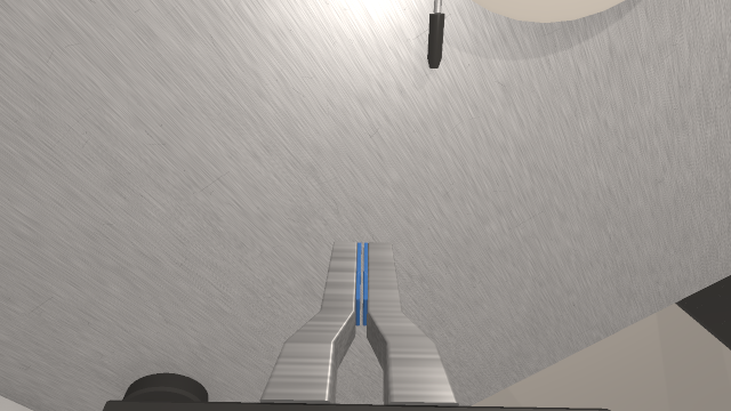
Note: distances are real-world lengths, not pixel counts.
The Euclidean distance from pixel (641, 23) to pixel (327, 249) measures 13 inches.
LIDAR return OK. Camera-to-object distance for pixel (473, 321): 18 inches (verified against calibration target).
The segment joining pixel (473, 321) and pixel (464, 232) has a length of 5 inches.
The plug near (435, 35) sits 11 inches from the camera.
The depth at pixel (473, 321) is 18 inches.
